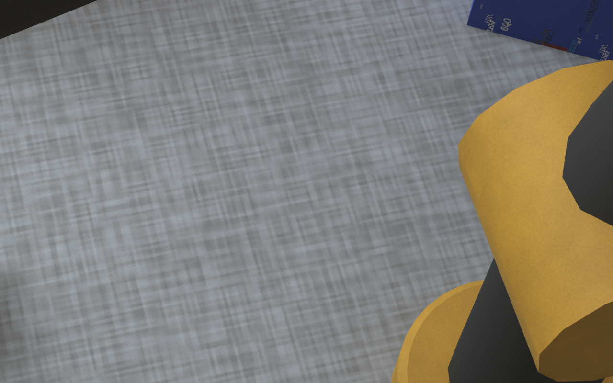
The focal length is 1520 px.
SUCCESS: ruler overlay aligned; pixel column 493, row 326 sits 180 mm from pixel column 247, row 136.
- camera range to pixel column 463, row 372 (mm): 544
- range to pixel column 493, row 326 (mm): 504
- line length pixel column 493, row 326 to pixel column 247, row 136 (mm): 180
